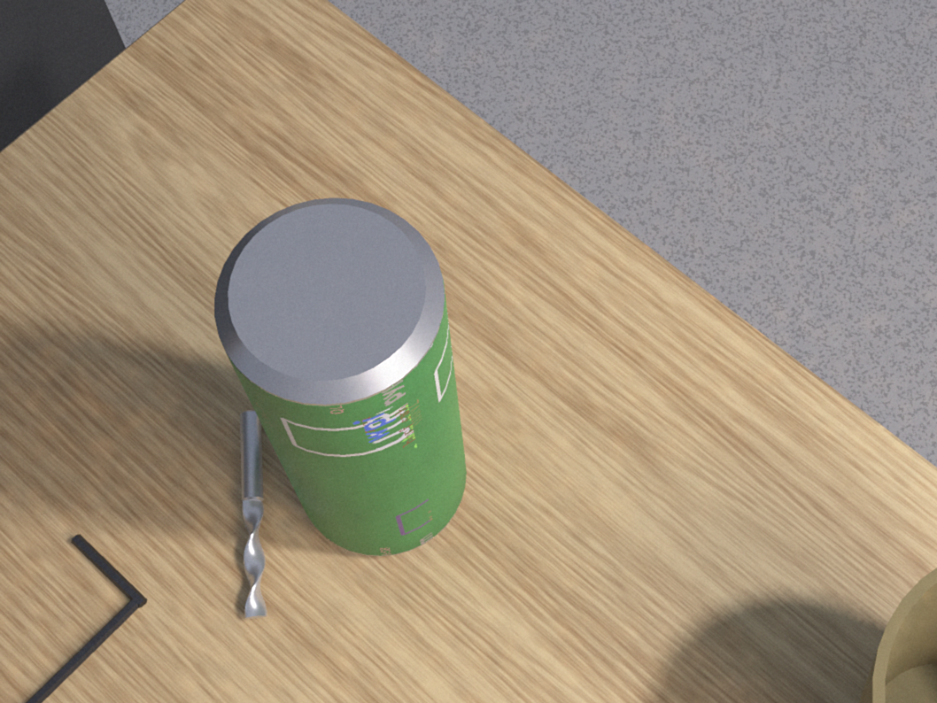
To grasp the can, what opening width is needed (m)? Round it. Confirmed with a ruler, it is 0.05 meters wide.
0.05 meters wide.
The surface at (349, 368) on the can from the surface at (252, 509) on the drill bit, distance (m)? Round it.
It comes to 0.13 meters.
